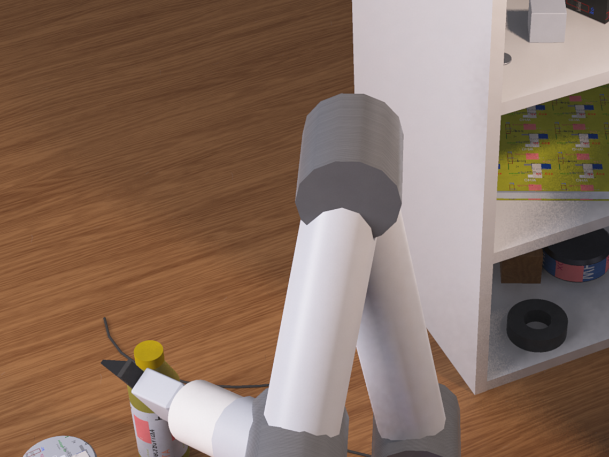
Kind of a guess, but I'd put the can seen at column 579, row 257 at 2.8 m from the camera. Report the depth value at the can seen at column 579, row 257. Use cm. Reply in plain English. That's 174.3 cm.
